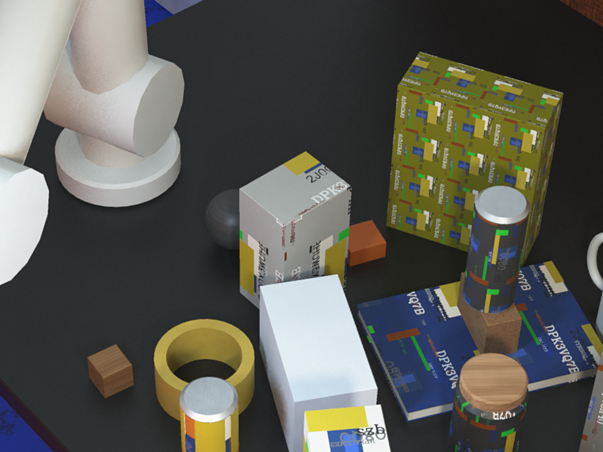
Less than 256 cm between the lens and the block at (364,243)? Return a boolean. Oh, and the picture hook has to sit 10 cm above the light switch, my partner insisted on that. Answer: True.
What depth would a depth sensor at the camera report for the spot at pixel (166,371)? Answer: About 157 cm.
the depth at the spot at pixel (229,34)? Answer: About 204 cm.
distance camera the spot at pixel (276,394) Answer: About 159 cm.
